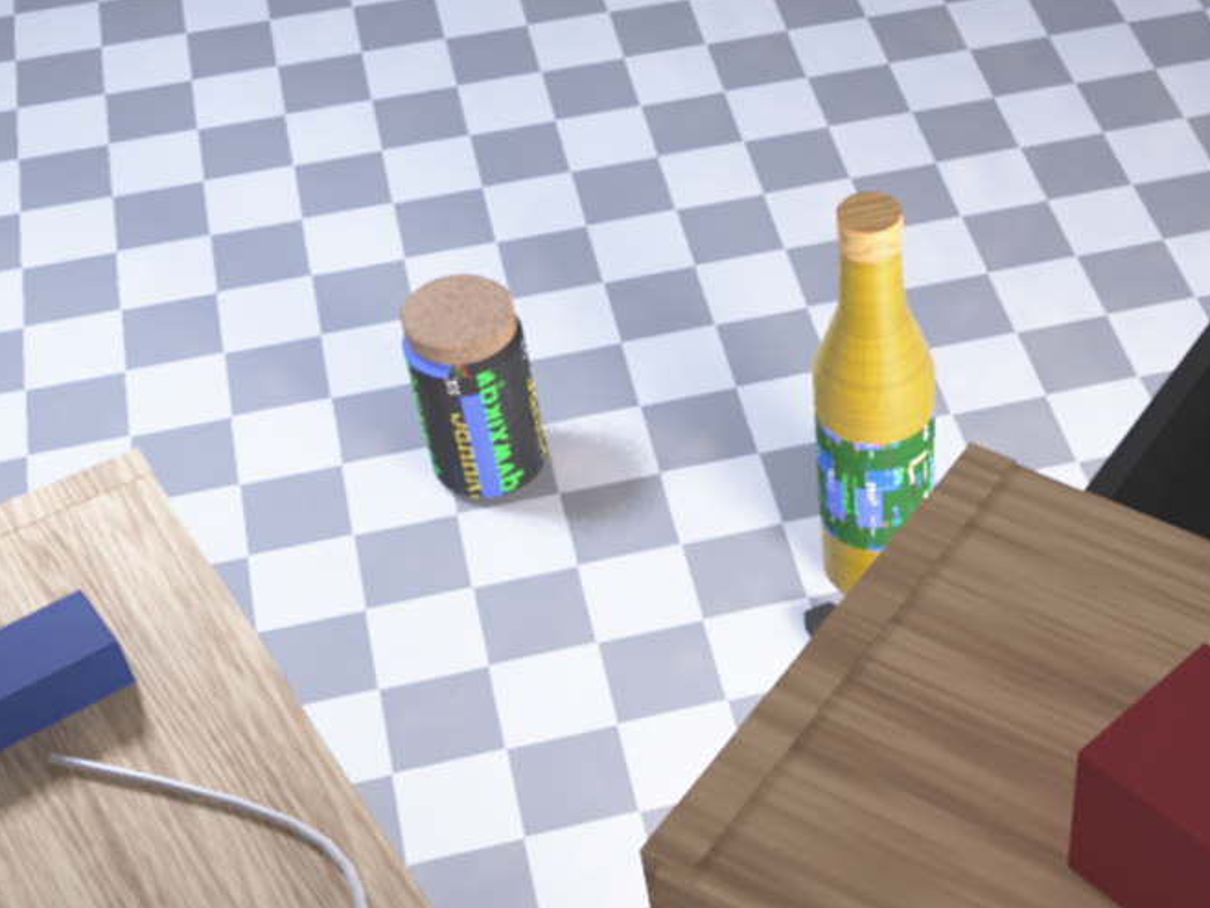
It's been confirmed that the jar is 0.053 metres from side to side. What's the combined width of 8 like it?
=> 0.424 metres
